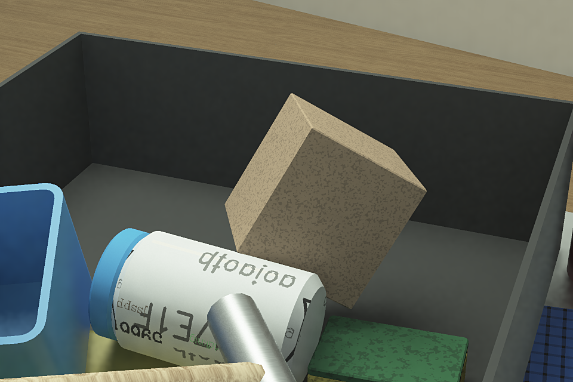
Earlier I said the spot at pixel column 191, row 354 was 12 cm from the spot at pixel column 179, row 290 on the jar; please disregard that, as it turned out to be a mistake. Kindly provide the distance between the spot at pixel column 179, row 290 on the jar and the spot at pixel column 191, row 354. 3.7 cm.
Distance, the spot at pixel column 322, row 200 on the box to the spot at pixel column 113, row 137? 32.7 cm.
